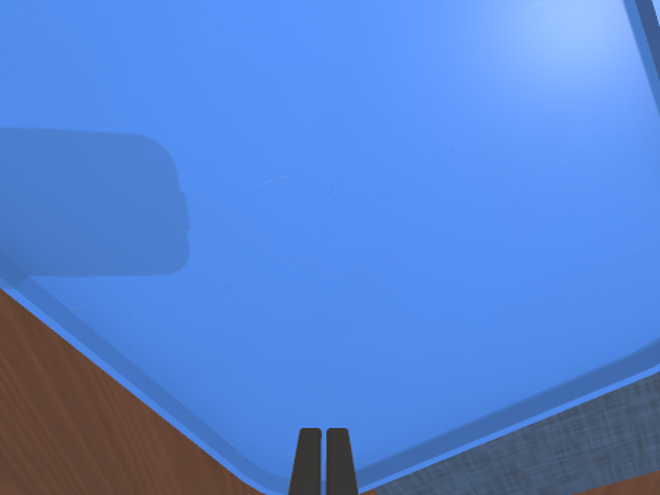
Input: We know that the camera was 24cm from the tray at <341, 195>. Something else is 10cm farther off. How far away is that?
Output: That comes to 34cm.
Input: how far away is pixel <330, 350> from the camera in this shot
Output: 29.1cm.
